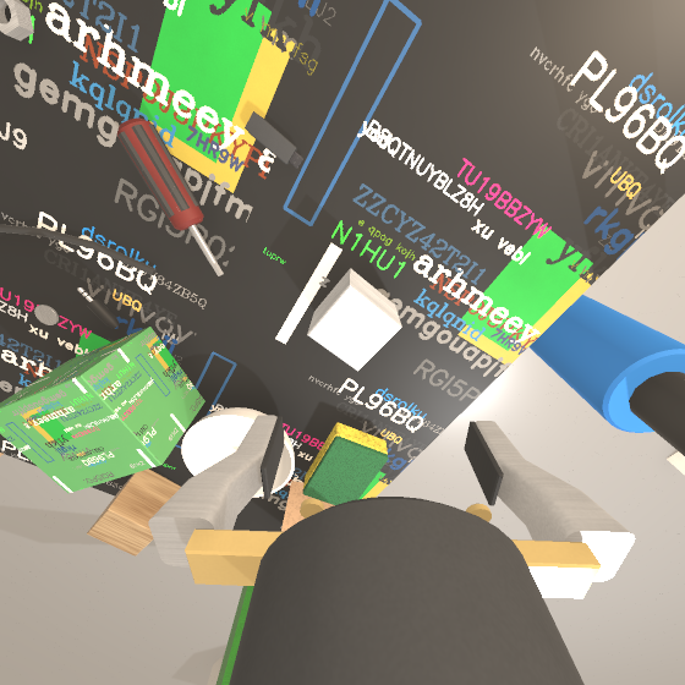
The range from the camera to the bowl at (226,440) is 34 centimetres.
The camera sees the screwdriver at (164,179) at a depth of 21 centimetres.
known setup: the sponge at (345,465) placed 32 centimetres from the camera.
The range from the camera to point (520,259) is 25 centimetres.
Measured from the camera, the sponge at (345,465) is 32 centimetres away.
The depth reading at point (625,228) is 24 centimetres.
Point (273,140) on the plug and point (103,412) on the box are 22 centimetres apart.
